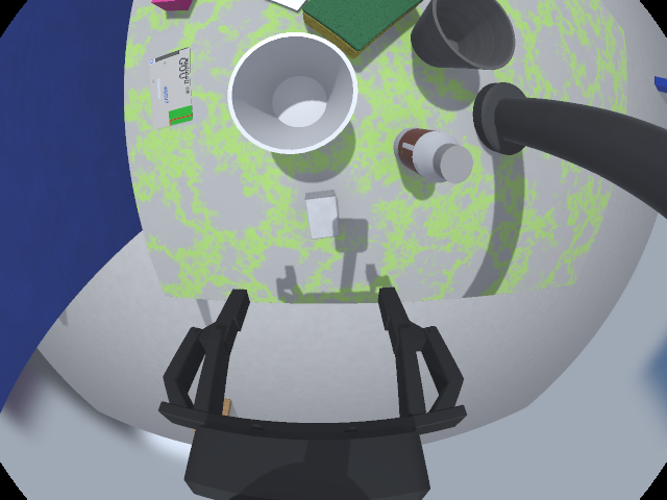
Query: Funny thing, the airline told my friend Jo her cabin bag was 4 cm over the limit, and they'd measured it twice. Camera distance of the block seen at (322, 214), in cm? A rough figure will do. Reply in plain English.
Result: Looks like 25 cm.
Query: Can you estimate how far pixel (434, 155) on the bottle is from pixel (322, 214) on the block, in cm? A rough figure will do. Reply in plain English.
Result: I'd say 12 cm.
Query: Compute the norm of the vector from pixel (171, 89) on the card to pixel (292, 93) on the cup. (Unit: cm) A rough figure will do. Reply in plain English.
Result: That's roughly 14 cm.
